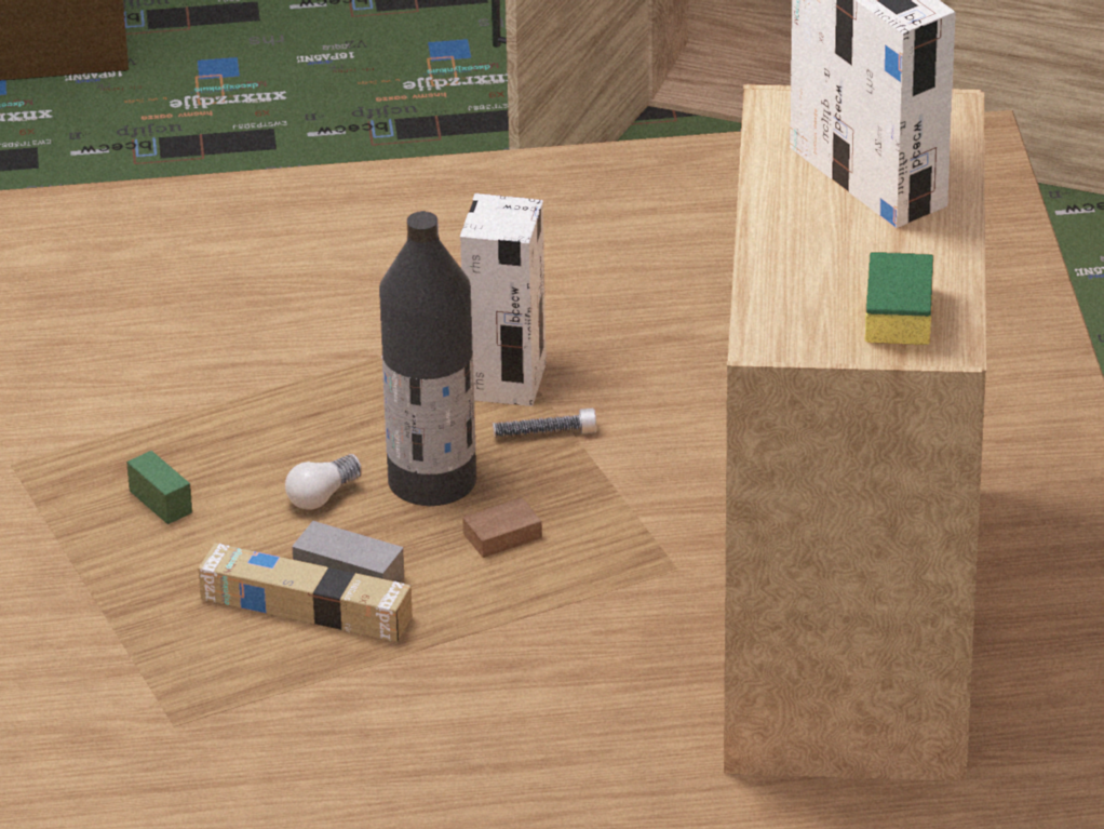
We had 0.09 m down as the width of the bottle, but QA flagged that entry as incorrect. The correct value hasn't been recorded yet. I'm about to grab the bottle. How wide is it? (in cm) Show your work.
Depth ≈ 477.7 cm
Endpoints: (383, 360), (472, 356)
Apparent size = √((472 − 383)² + (360 − 356)²) = 89 px
Focal length ≈ 4970 px
Physical size = depth × apparent size ÷ focal length = 477.7 × 89 ÷ 4970 = 8.6 cm
